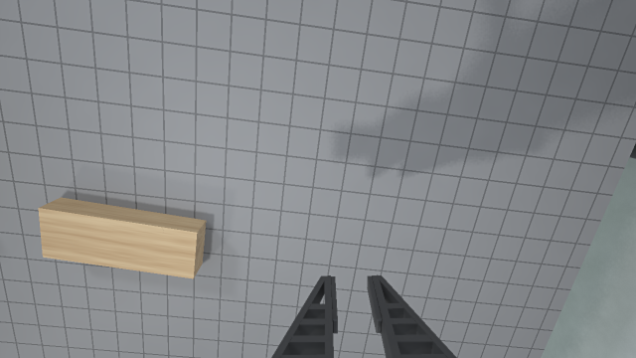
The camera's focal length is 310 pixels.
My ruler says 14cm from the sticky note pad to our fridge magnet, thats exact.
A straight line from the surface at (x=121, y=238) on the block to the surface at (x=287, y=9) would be 17cm long.
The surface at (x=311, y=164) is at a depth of 20cm.
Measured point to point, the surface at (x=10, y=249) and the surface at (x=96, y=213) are 8cm apart.
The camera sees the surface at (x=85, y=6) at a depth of 17cm.
